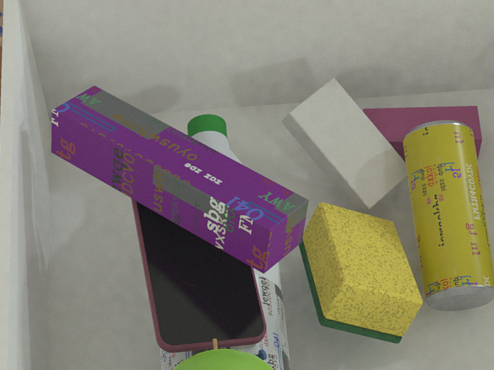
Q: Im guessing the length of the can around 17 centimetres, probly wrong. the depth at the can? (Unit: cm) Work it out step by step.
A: True span ≈ 14.0 cm
Opposite edges: (437, 120), (463, 310)
Span in pixels = sqrt((463 - 437)^2 + (310 - 120)^2) = 192 px
Focal length ≈ 1330 px
Distance from the camera = focal length * true span / span in pixels = 1330 * 14.0 / 192 = 97.0 cm
